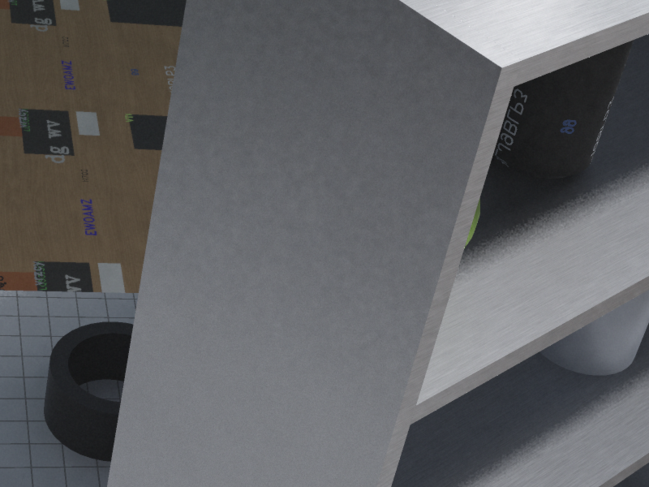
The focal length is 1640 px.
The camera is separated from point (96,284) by 235.7 centimetres.
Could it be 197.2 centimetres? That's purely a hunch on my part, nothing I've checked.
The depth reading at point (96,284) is 235.7 centimetres.
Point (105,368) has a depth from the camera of 128.1 centimetres.
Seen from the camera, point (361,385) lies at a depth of 75.3 centimetres.
